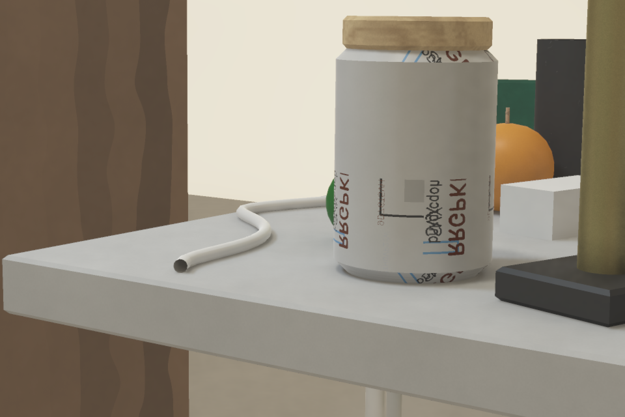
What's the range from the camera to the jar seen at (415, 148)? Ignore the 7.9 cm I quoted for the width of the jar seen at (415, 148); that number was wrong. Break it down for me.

Real size ≈ 7.4 cm
Edges: (335, 148), (495, 150)
Size in pixels = √((495 - 335)² + (150 - 148)²) = 160 px
Focal length ≈ 1270 px
Depth = focal length · real size / size in pixels = 1270 · 7.4 / 160 = 58.7 cm
